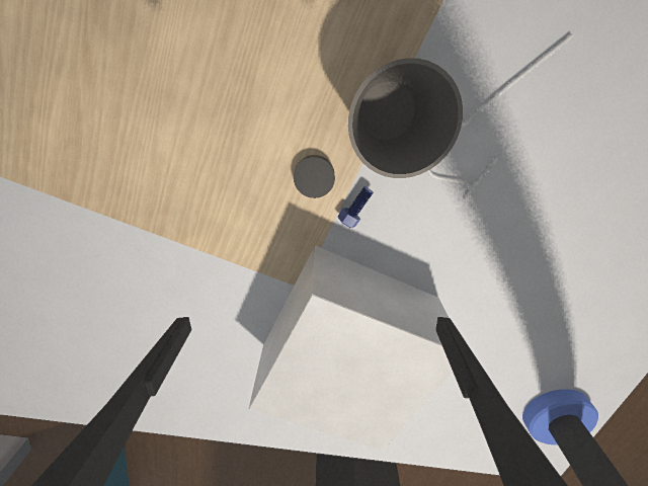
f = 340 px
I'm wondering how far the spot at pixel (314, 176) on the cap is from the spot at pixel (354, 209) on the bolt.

Around 0.05 meters.

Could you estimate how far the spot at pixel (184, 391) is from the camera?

Around 0.464 meters.

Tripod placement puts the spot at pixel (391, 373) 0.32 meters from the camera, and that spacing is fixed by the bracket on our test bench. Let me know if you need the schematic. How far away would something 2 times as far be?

0.64 meters.

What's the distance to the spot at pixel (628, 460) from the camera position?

Around 1.745 meters.

